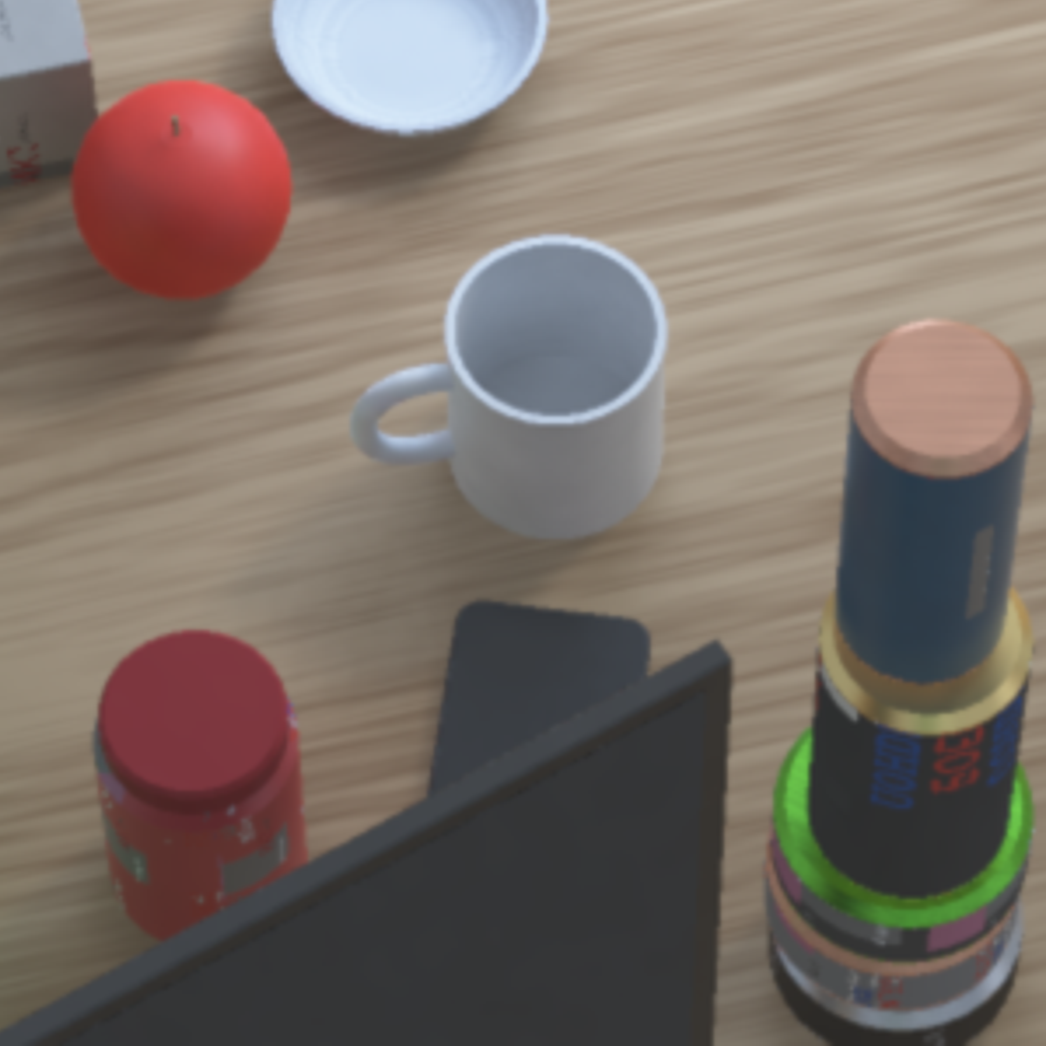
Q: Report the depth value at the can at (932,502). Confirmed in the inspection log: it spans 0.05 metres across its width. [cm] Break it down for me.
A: Real size = 5.0 cm (from the question)
Edge pixels: (845, 496), (1020, 510)
Size in the image = √((1020 − 845)² + (510 − 496)²) = 176 px
Focal length ≈ 5960 px
Depth = focal length × real size ÷ size in the image = 5960 × 5.0 ÷ 176 = 169.3 cm
